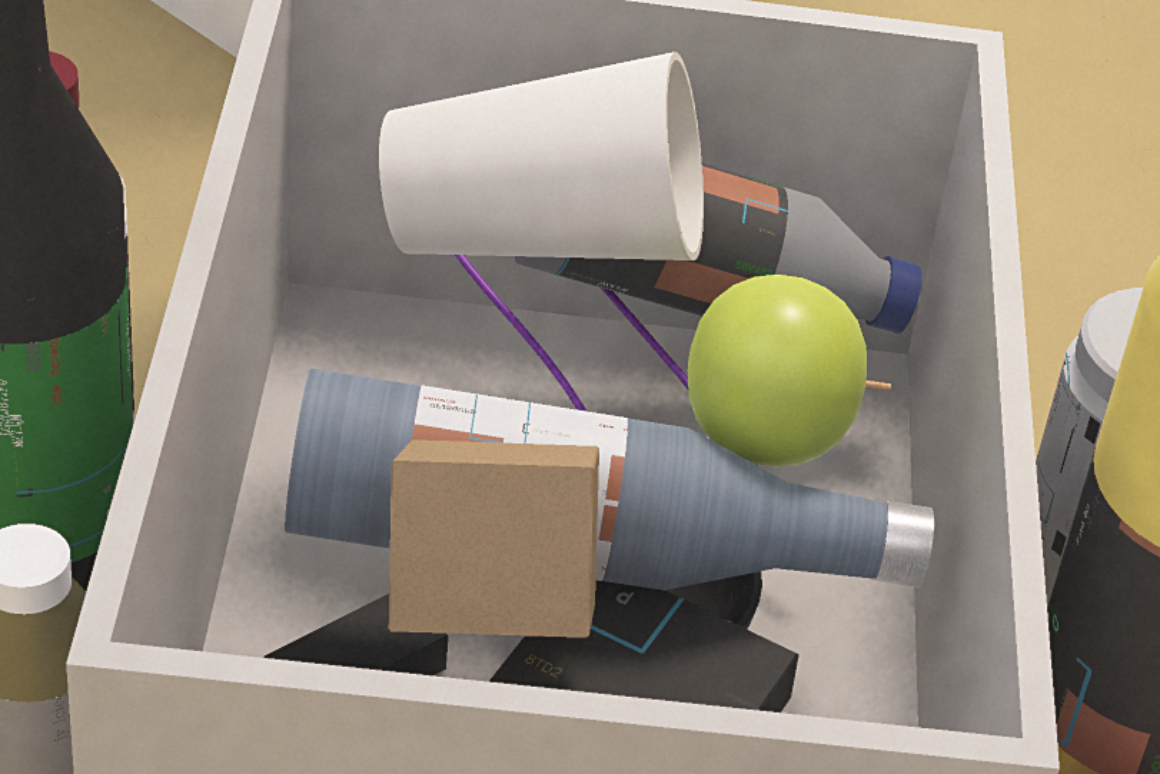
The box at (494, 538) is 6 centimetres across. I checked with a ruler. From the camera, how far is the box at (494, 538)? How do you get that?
Physical size = 6.0 cm (given)
Edge pixels: (390, 535), (595, 541)
Size in pixels = sqrt((595 - 390)**2 + (541 - 535)**2) = 205 px
Focal length ~ 2690 px
Distance from the camera = focal length * physical size / size in pixels = 2690 * 6.0 / 205 = 78.7 cm
